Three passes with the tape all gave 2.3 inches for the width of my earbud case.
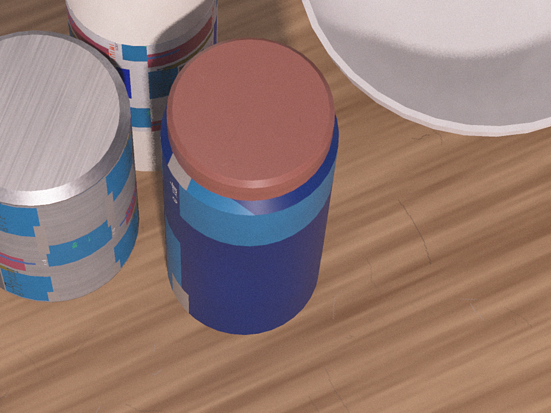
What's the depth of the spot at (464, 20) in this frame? ~33.9 inches
